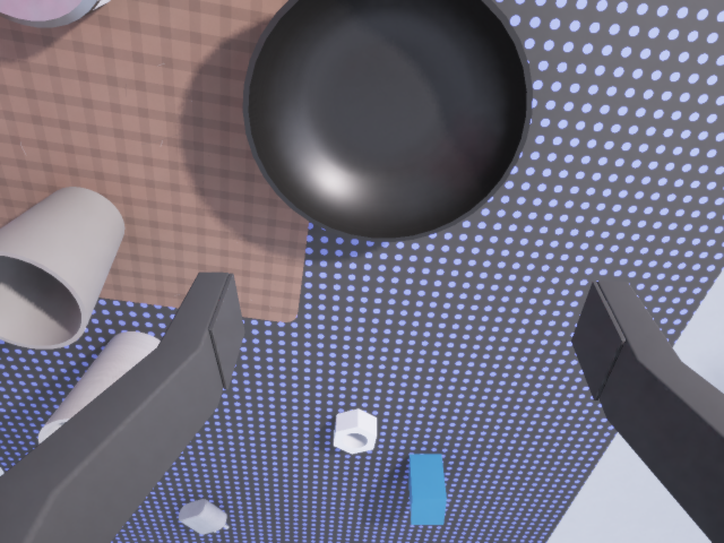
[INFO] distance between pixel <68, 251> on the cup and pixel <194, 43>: 13.8 centimetres
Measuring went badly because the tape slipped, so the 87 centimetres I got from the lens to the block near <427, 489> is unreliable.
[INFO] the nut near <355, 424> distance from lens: 47.8 centimetres
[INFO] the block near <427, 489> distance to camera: 50.6 centimetres
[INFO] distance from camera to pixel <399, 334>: 42.9 centimetres
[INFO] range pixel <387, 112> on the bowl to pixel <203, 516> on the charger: 50.4 centimetres
